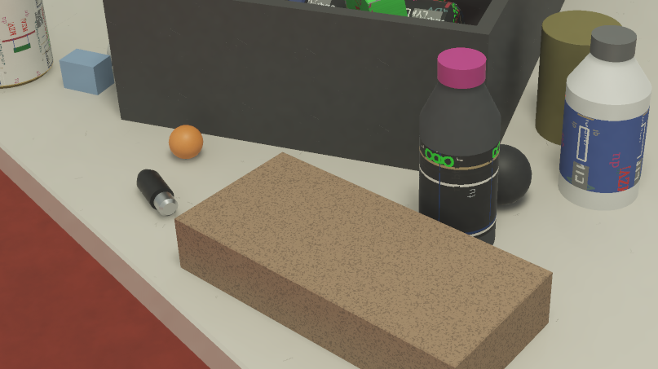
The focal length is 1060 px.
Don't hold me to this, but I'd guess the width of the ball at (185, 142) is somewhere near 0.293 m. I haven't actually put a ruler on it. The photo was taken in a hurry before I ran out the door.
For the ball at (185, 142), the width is 0.024 m.
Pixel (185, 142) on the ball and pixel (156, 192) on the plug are 0.061 m apart.
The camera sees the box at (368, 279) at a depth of 0.615 m.
